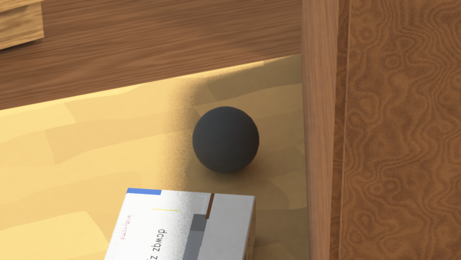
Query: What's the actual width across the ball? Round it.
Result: approximately 4 centimeters
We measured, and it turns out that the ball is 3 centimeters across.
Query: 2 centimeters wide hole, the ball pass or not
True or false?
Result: false
